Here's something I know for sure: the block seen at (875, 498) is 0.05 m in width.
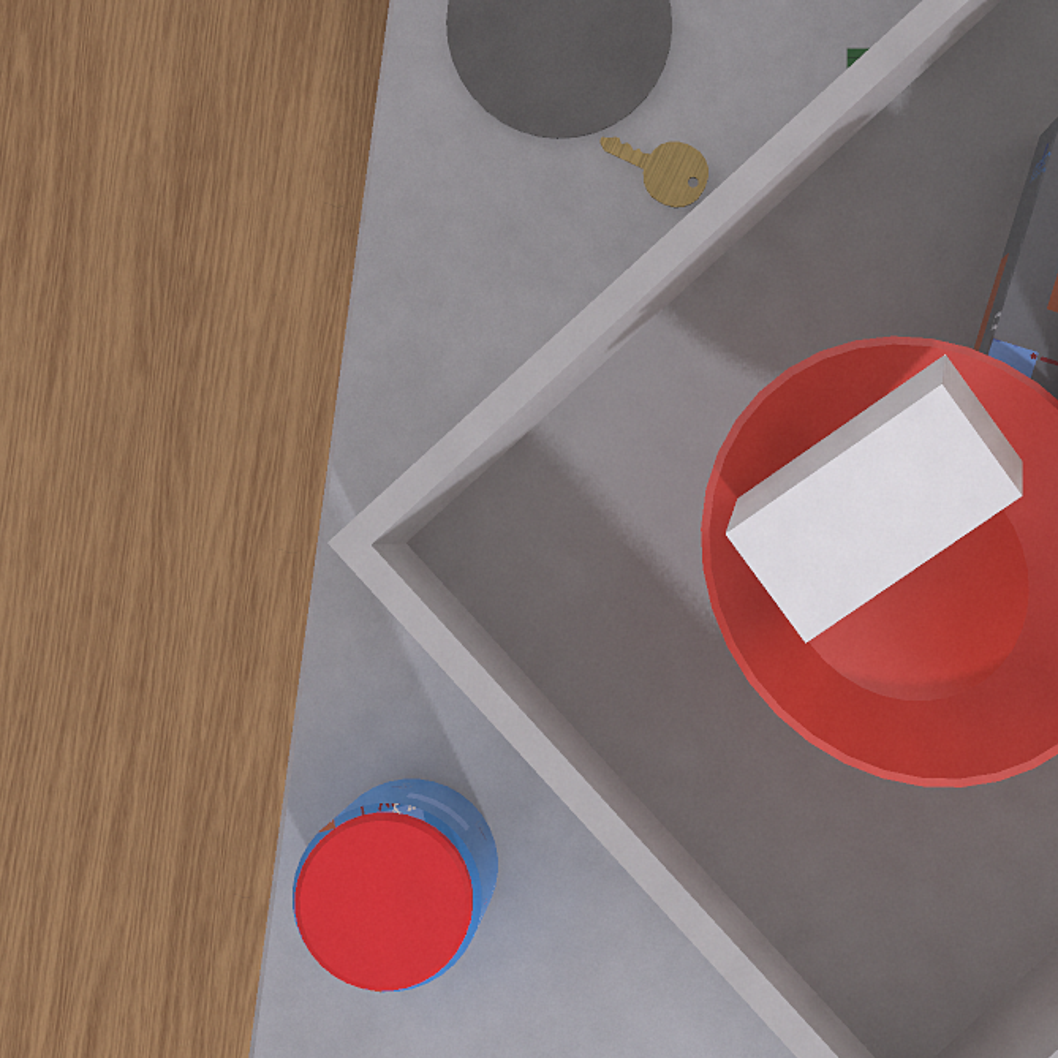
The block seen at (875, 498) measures 0.05 m across.
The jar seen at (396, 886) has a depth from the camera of 1.19 m.
